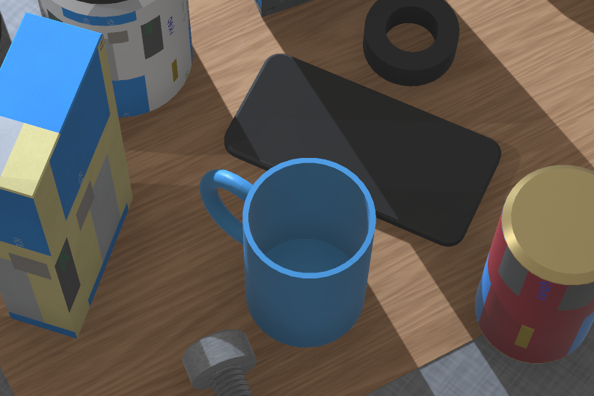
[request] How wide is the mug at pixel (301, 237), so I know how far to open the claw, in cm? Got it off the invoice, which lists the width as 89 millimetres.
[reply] 8.9
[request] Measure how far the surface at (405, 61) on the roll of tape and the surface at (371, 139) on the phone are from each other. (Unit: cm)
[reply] 6.1
